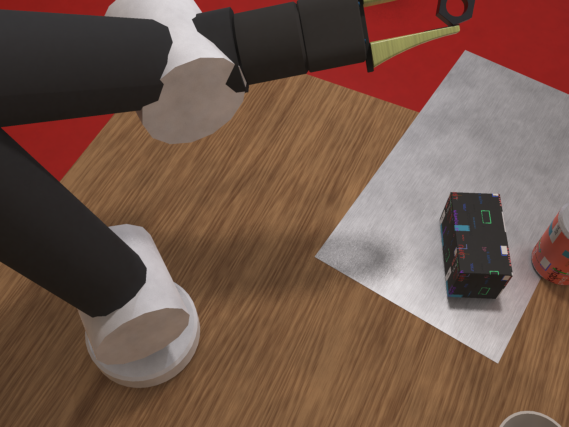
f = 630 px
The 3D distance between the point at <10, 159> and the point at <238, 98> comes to 24.2 centimeters.
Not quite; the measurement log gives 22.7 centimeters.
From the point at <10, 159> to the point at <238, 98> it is 22.7 centimeters.
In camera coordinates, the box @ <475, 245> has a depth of 76.2 centimeters.
